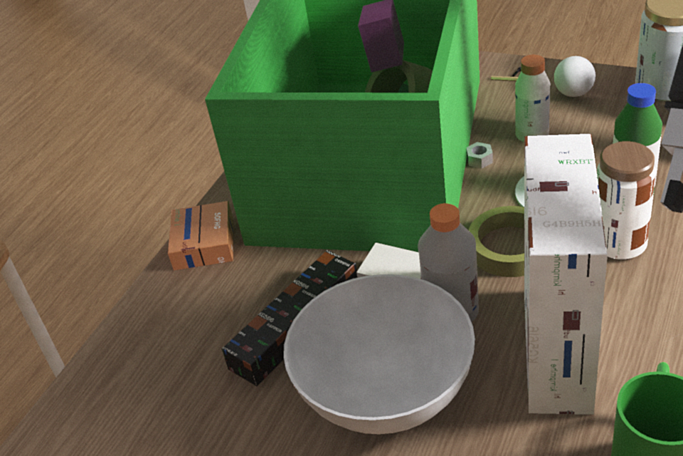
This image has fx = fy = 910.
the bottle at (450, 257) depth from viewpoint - 92.9 cm
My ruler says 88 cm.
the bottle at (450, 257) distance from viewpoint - 88 cm
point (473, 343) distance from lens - 83.1 cm
